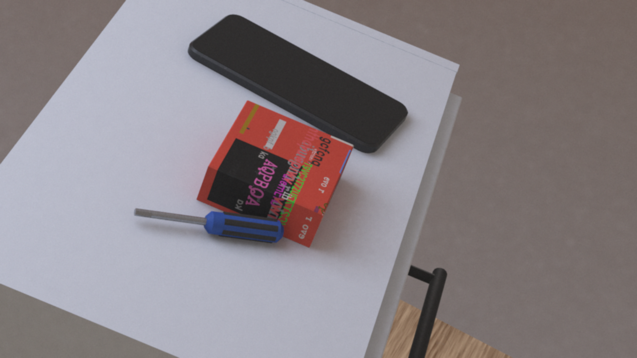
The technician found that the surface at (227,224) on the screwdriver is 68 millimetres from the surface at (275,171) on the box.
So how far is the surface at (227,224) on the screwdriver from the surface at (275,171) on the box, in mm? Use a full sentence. The segment joining the surface at (227,224) on the screwdriver and the surface at (275,171) on the box has a length of 68 millimetres.
